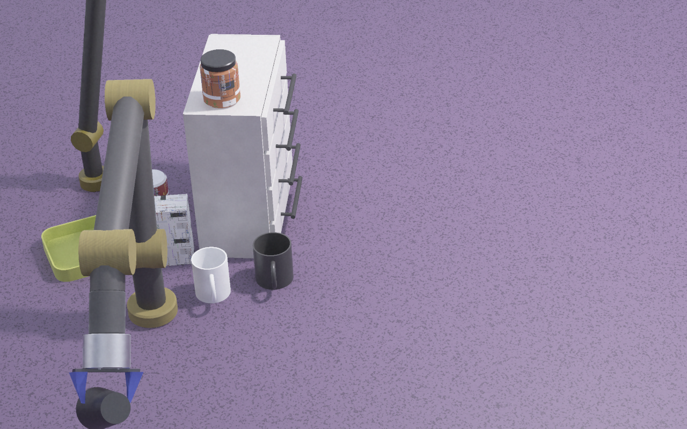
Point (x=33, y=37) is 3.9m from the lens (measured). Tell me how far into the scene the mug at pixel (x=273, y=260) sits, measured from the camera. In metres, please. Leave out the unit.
2.9
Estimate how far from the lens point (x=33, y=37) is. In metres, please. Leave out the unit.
3.9
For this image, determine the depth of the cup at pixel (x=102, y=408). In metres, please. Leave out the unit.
2.28
